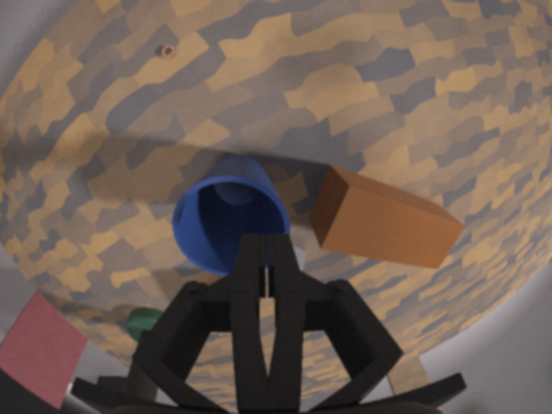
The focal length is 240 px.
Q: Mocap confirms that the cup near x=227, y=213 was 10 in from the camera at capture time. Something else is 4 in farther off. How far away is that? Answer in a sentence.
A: It works out to 14 in.
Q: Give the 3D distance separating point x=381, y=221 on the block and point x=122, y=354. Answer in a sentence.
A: The direct distance between point x=381, y=221 on the block and point x=122, y=354 works out to 25 in.
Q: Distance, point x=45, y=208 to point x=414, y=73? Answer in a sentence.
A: Measured point to point, point x=45, y=208 and point x=414, y=73 are 21.2 in apart.
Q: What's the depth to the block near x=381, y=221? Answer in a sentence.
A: The camera is separated from the block near x=381, y=221 by 9 in.
